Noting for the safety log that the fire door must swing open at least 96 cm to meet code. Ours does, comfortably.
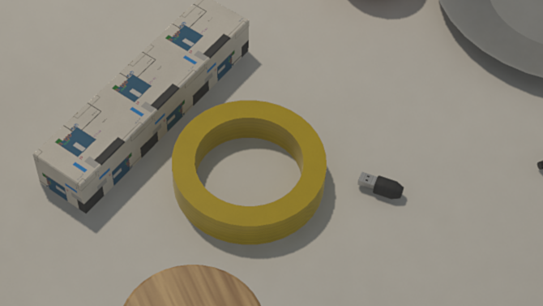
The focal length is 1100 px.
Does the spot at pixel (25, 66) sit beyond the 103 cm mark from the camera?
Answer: nope
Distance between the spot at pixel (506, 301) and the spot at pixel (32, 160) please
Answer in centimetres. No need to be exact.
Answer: 35 cm
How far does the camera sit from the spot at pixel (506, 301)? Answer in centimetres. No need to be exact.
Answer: 73 cm
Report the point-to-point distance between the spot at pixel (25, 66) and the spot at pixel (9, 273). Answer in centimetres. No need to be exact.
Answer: 18 cm
